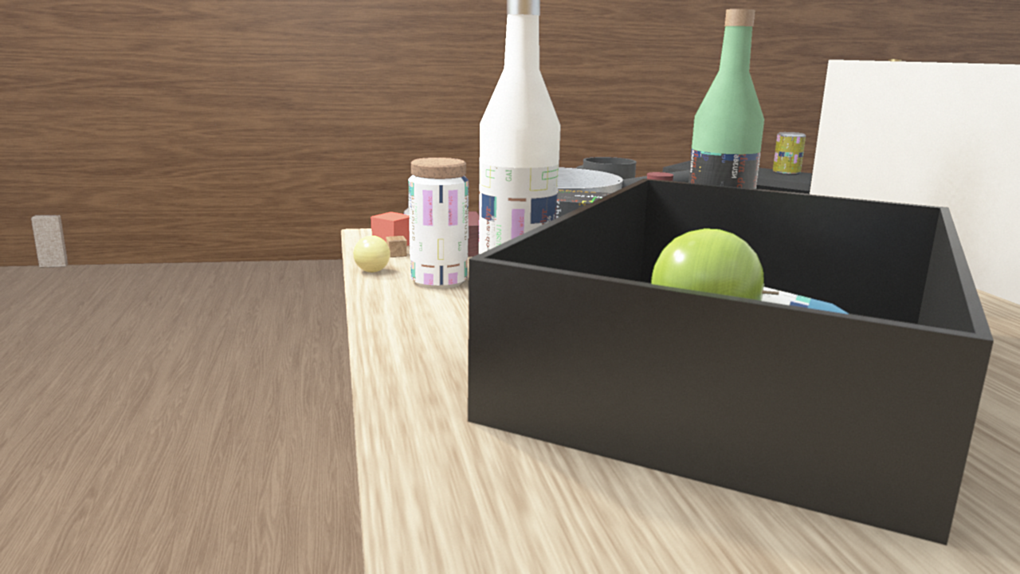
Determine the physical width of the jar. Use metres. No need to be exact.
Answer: 0.06 m
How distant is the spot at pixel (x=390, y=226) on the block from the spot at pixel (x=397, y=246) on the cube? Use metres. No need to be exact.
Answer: 0.04 m
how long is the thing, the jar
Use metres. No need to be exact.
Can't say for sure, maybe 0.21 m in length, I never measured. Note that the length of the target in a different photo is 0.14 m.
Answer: 0.14 m
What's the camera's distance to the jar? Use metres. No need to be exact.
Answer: 0.81 m
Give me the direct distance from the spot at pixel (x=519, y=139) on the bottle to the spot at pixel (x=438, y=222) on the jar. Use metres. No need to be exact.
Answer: 0.16 m
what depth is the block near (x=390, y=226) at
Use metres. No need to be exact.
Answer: 0.98 m
